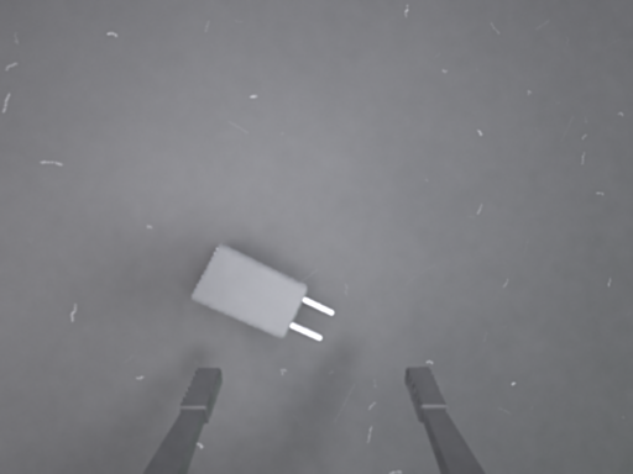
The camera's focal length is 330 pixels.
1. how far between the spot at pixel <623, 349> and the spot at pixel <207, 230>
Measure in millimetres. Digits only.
287
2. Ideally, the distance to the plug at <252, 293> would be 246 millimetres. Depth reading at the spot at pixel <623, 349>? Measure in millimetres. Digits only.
229
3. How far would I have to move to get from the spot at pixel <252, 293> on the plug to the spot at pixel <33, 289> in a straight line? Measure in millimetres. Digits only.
87
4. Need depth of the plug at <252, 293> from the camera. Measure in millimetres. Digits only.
136
